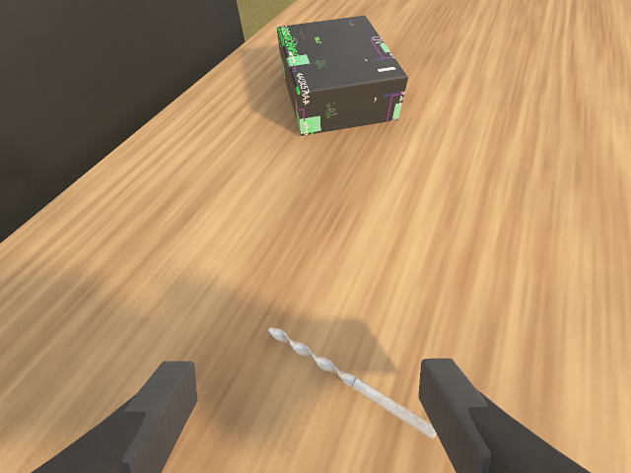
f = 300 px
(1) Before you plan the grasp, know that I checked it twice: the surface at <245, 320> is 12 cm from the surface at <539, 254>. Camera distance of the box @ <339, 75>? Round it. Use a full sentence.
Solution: Relative to the camera, the box @ <339, 75> sits at a depth of 15 cm.
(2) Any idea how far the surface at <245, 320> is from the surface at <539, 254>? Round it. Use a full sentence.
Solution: A string stretched from the surface at <245, 320> to the surface at <539, 254> would measure 12 cm.
